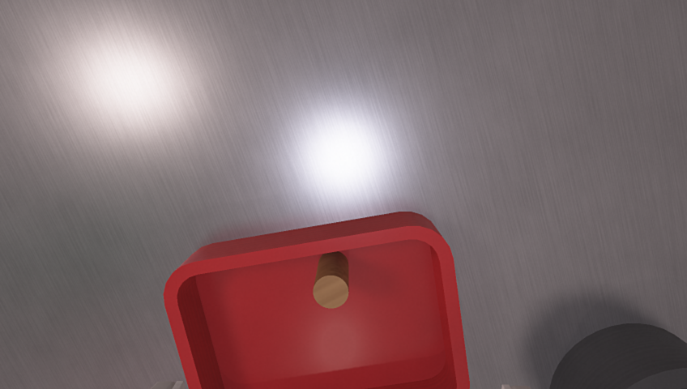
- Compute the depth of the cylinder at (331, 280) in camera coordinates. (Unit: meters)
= 0.226
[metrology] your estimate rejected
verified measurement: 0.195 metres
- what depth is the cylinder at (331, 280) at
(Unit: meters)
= 0.195
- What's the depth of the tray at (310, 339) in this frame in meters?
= 0.24
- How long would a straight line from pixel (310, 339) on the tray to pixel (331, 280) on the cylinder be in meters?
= 0.064
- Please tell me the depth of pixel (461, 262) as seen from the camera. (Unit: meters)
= 0.232
